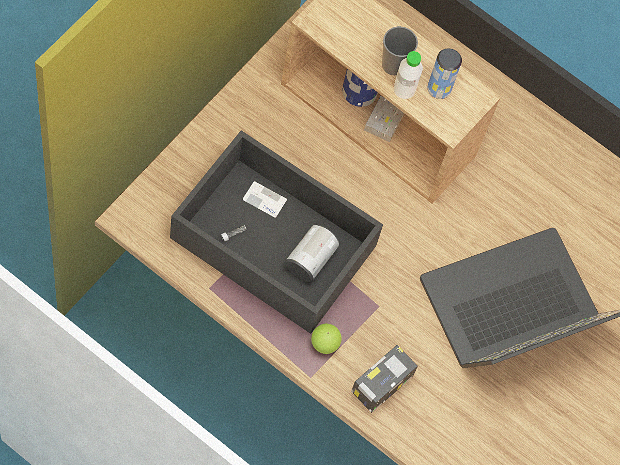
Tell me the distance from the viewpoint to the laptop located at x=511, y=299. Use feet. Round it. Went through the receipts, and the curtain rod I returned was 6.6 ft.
13
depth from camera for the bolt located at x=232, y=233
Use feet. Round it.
13
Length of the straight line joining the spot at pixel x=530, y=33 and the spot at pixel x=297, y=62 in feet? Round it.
4
